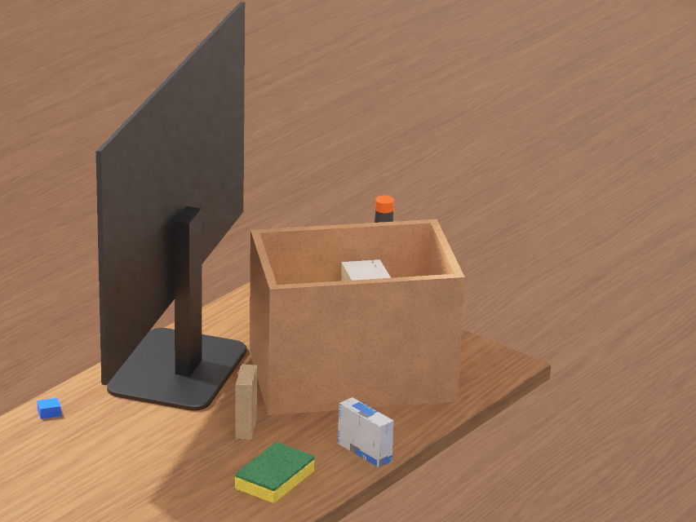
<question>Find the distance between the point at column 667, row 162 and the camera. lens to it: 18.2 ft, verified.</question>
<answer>18.2 ft</answer>
